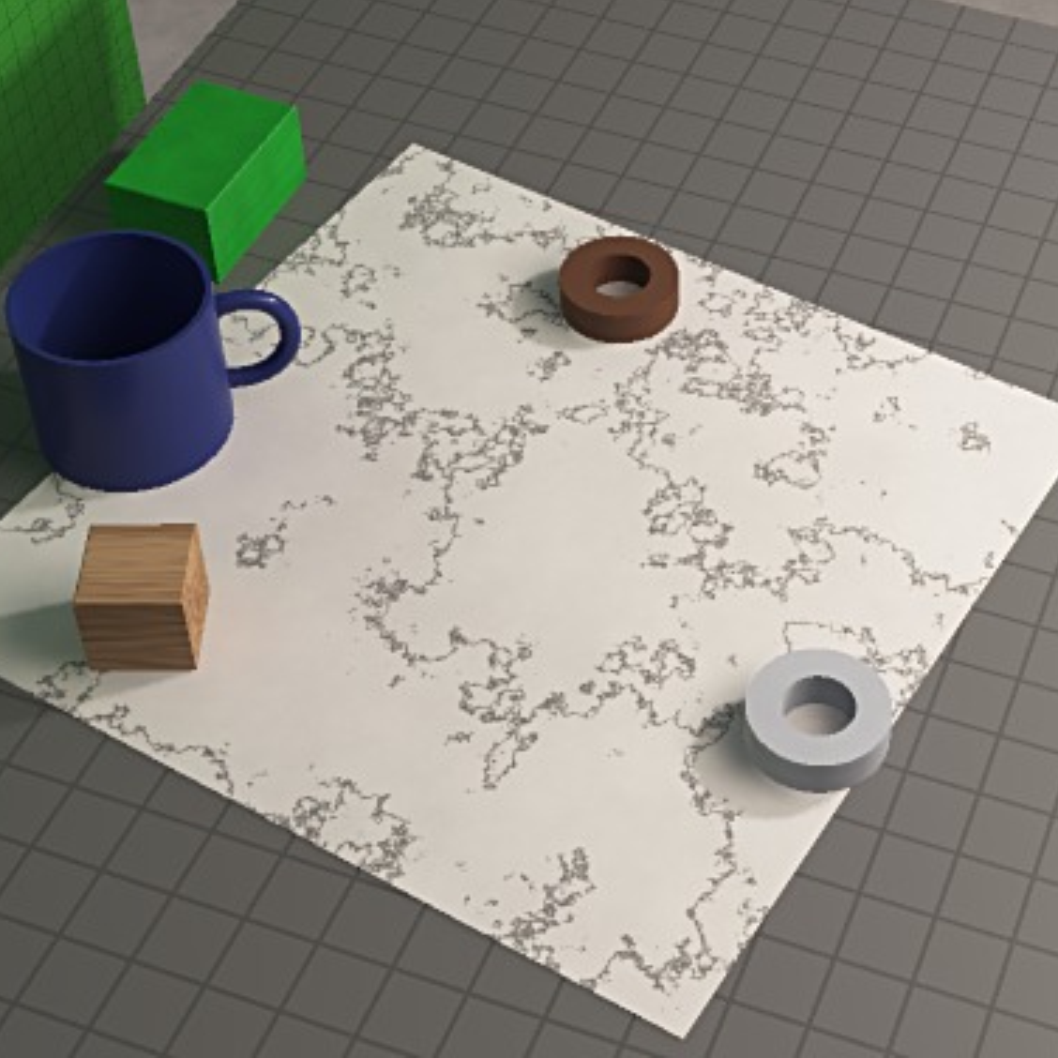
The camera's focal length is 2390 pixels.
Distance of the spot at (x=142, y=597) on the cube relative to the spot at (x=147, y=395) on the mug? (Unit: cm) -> 10.9
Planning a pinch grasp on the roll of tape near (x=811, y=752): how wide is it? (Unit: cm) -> 6
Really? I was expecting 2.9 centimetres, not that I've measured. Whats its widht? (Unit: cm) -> 6
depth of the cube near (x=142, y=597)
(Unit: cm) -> 100.4
